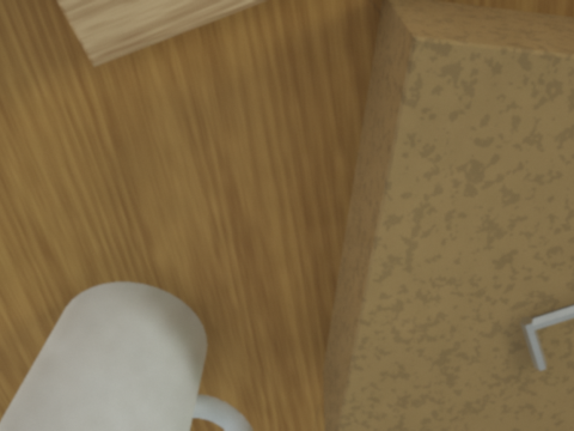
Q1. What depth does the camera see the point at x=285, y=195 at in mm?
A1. 231 millimeters

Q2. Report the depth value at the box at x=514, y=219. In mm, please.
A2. 161 millimeters

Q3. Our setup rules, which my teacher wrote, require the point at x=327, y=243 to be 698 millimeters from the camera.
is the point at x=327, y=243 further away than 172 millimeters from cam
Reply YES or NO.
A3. YES

